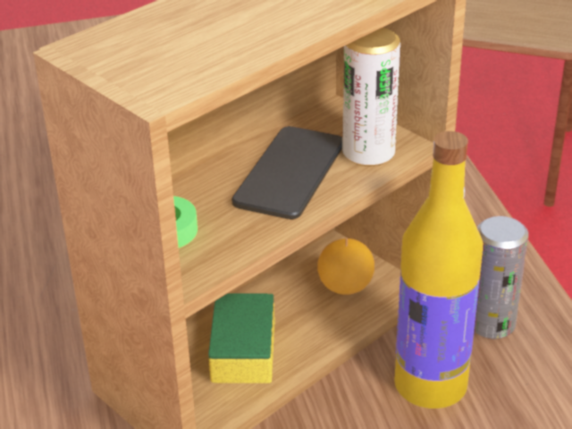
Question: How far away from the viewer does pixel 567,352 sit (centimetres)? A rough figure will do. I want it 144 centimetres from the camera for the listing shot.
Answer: 119 centimetres

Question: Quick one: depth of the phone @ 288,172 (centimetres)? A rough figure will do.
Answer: 110 centimetres

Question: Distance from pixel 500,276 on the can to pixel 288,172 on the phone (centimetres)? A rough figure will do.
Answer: 25 centimetres

